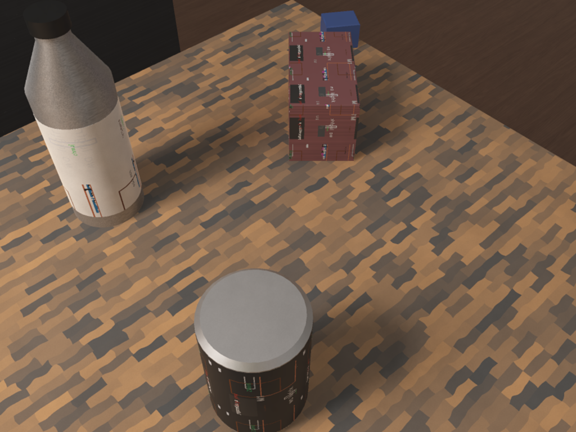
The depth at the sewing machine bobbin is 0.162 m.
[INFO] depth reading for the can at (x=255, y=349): 0.352 m
